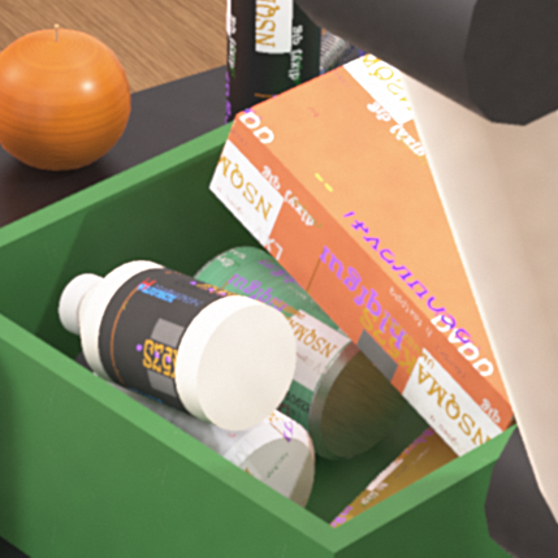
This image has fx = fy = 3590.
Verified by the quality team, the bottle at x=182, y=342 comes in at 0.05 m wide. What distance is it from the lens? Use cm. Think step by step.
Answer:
Physical size ≈ 5.0 cm, as given
Edge pixels: (153, 400), (198, 281)
Apparent size = √((198 - 153)² + (400 - 281)²) = 127 px
Distance from the camera = focal length × physical size / apparent size = 3590 × 5.0 / 127 = 141.3 cm
